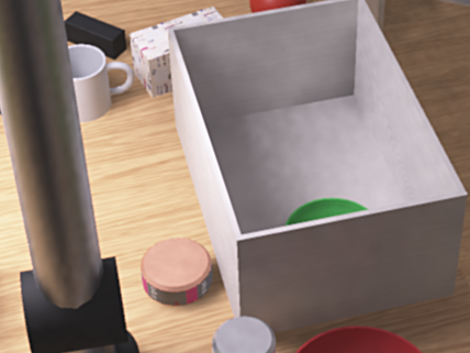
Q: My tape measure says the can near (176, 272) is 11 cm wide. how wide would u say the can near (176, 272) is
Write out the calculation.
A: True size = 11.0 cm, as given
Answer: 11.0 cm
